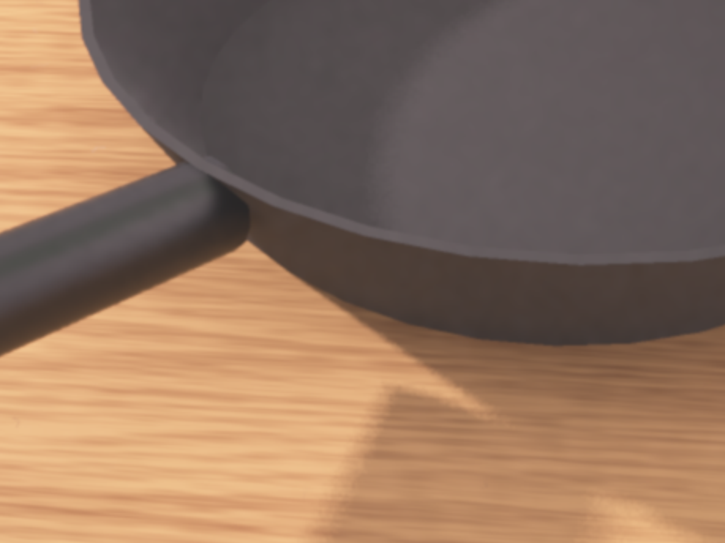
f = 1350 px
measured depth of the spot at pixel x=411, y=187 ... 34.2 cm.
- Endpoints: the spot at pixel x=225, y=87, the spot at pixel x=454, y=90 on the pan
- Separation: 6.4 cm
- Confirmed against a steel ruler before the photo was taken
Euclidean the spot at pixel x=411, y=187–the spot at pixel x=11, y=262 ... 12.3 cm.
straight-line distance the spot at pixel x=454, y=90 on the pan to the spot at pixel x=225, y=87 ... 6.4 cm.
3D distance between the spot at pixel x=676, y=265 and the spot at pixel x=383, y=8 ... 17.7 cm.
